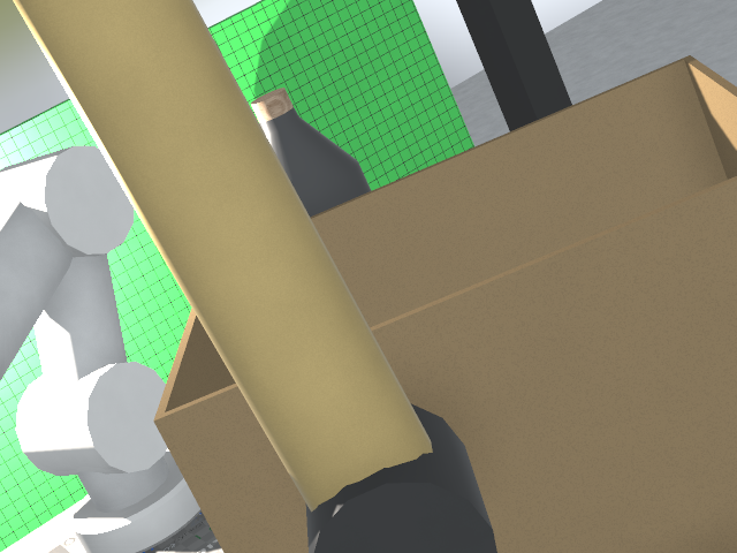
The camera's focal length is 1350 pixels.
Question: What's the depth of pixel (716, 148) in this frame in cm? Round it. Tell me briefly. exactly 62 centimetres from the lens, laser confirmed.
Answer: Based on your figure, 62 centimetres.

